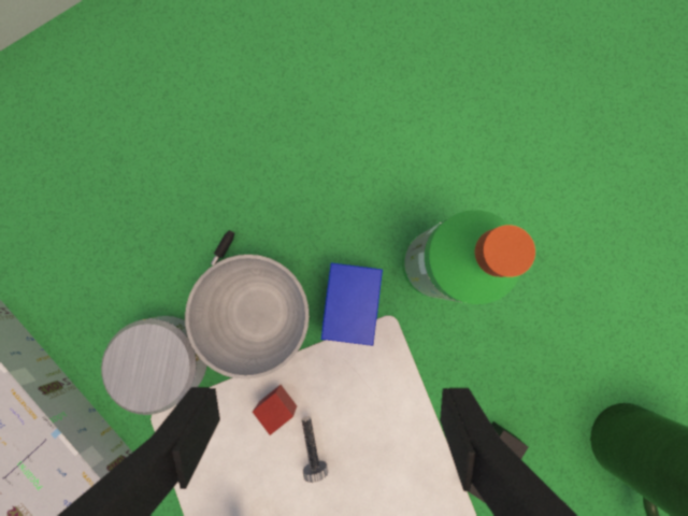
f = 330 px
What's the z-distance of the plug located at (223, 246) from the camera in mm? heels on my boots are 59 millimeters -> 334 millimeters.
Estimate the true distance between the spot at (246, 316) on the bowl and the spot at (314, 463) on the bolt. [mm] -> 152 millimeters.
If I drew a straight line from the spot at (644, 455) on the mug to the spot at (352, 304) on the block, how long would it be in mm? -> 273 millimeters.
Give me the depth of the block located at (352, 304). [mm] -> 296 millimeters.
